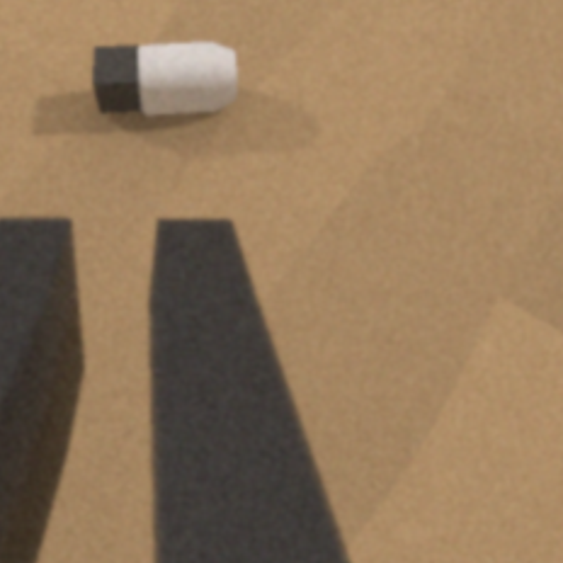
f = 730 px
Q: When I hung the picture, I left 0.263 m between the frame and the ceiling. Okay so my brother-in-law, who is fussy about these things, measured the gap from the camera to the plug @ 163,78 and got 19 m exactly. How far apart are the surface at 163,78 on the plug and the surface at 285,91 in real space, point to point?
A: ~0.037 m
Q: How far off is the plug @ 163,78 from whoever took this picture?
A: I think there's been a mix-up: it looks like 0.174 m, not 19 m.
